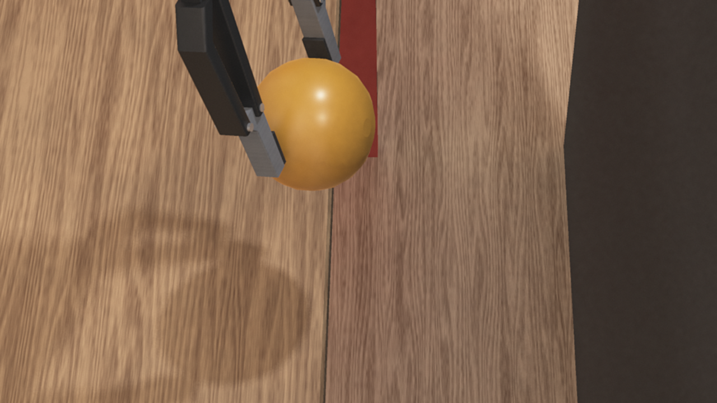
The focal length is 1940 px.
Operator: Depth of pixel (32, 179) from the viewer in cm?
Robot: 124.1 cm.
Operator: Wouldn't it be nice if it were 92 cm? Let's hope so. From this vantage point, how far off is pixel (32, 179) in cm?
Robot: 124.1 cm.
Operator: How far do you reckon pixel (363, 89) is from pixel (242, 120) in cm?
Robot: 9.6 cm.
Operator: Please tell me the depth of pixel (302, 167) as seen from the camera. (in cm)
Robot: 104.6 cm.
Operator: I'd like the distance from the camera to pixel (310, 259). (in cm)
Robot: 119.9 cm.
